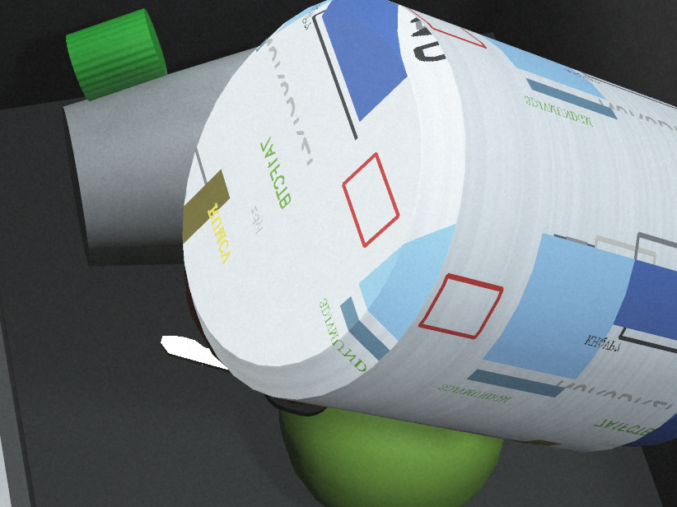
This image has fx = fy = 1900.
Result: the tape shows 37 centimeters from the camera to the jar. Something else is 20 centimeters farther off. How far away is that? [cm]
That would be 57 centimeters.
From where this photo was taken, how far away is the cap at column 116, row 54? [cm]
59.2 centimeters from the camera.
